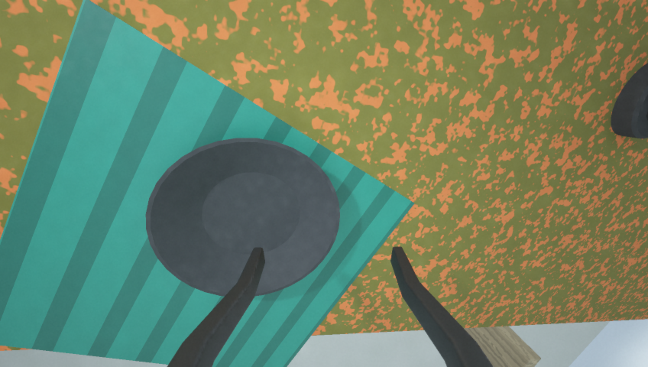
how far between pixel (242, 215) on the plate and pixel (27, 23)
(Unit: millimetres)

That's roughly 176 millimetres.

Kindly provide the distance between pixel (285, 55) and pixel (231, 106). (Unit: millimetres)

Estimated: 57 millimetres.

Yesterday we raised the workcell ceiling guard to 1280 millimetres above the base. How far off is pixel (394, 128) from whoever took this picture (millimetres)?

Pixel (394, 128) sits about 222 millimetres away.

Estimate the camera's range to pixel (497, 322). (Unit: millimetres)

Approximately 416 millimetres.

